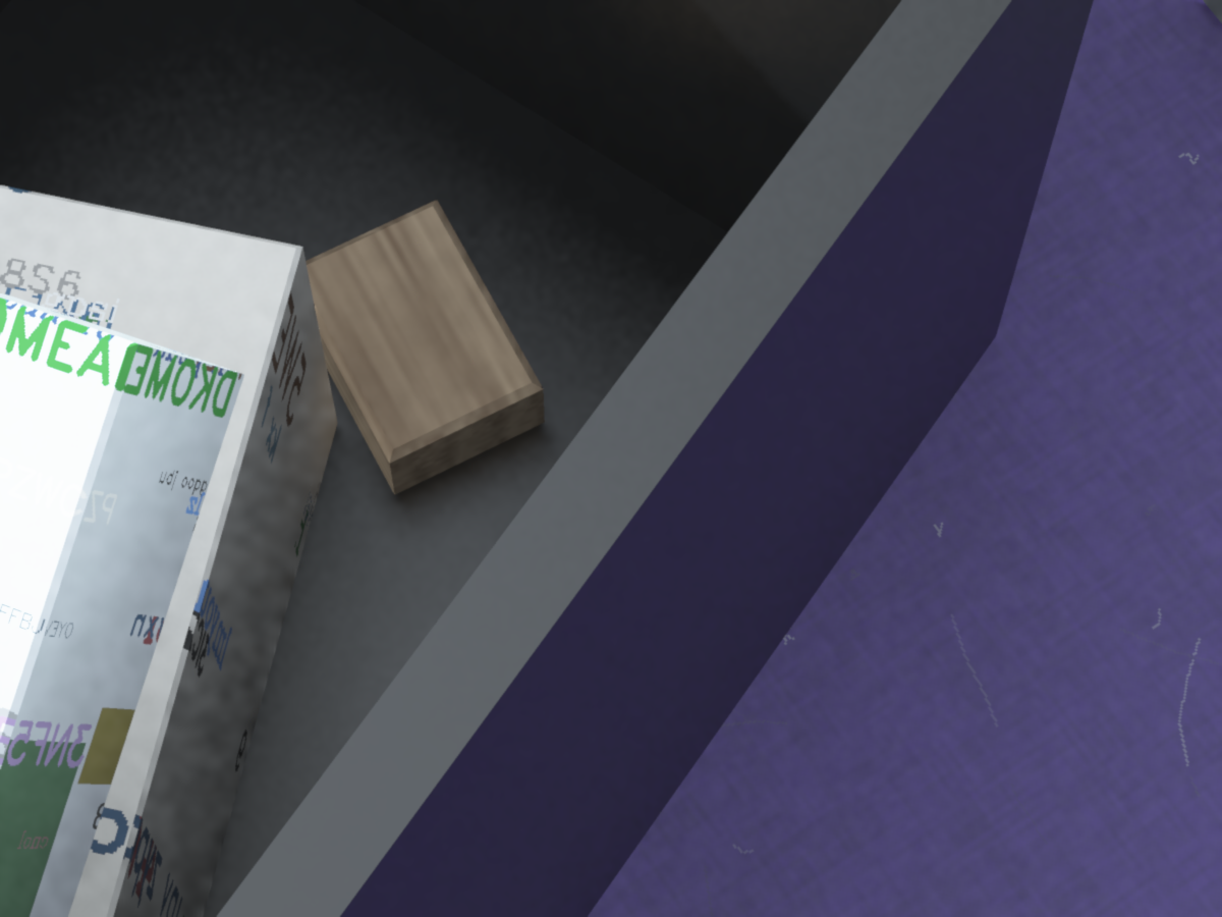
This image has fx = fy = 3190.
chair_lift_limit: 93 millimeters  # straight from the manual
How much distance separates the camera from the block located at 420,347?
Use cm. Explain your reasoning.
Real span: about 4.4 cm
Edges: (358, 236), (475, 454)
Span in the image = sqrt((475 - 358)^2 + (454 - 236)^2) = 247 px
Depth = focal length * real span / span in the image = 3190 * 4.4 / 247 = 56.8 cm
